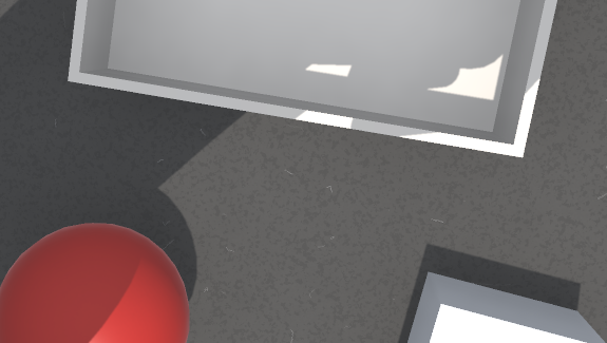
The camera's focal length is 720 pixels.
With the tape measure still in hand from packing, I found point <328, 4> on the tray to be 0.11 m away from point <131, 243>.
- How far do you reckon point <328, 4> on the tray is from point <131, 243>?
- 0.11 m, as you mentioned.
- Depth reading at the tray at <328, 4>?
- 0.26 m from the camera.
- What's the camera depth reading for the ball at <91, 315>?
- The depth is 0.221 m.
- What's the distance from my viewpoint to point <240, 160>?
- 0.275 m.
